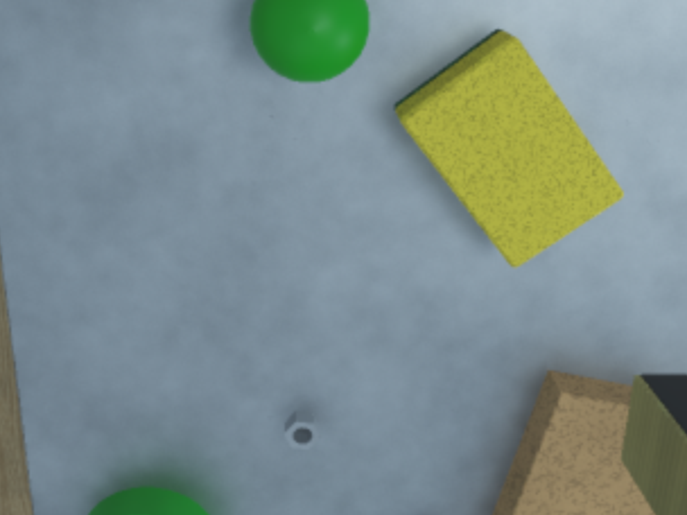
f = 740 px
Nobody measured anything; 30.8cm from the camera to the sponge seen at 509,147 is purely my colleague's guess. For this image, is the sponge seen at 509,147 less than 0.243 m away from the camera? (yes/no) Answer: No.
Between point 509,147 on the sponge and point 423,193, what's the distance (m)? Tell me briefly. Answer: Close to 0.058 m.
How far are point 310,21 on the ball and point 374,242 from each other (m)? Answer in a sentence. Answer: They're about 0.149 m apart.
